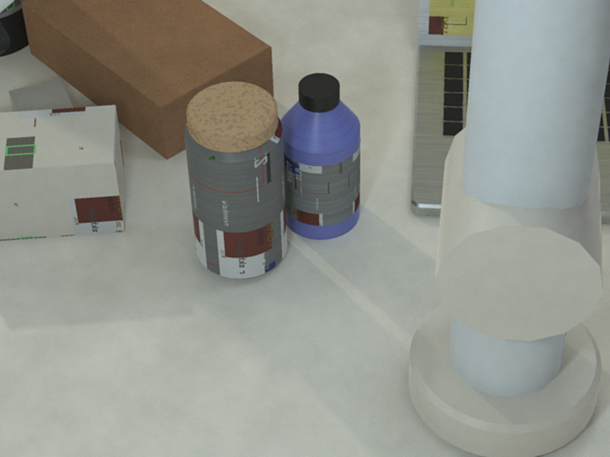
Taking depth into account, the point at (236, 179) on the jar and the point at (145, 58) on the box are 226 mm apart.
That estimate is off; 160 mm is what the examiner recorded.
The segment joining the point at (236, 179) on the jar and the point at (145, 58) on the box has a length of 160 mm.
